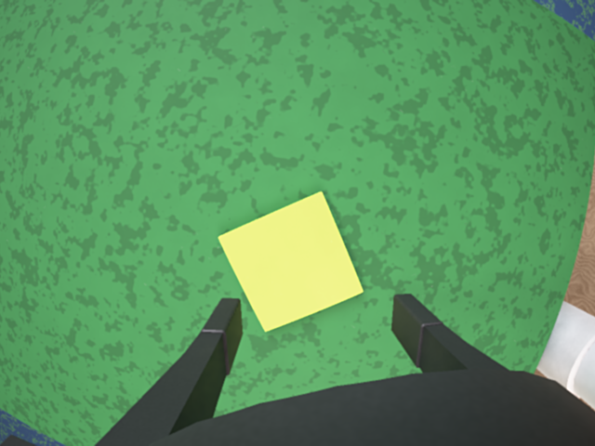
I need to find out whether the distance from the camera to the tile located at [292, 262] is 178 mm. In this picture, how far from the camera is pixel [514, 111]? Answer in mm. approx. 205 mm
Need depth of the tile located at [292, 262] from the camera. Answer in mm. approx. 215 mm
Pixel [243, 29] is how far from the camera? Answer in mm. approx. 196 mm
